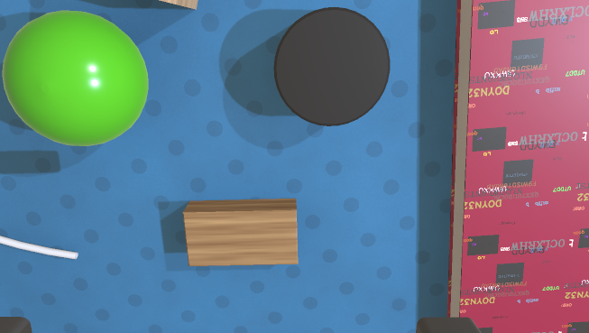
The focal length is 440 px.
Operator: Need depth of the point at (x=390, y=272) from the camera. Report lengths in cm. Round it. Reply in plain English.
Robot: In camera coordinates, the point at (x=390, y=272) has a depth of 25 cm.
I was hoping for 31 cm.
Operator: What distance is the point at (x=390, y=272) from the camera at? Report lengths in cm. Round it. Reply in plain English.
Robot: The range from the camera to the point at (x=390, y=272) is 25 cm.
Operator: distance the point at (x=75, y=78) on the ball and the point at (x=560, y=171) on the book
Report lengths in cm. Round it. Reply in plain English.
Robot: The Euclidean distance from the point at (x=75, y=78) on the ball to the point at (x=560, y=171) on the book measures 22 cm.
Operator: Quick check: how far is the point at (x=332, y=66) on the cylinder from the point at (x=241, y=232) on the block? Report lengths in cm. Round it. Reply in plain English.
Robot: As the crow flies, the point at (x=332, y=66) on the cylinder to the point at (x=241, y=232) on the block is 9 cm.
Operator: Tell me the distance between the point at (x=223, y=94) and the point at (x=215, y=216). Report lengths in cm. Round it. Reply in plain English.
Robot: Measured in 3D, the distance from the point at (x=223, y=94) to the point at (x=215, y=216) is 6 cm.
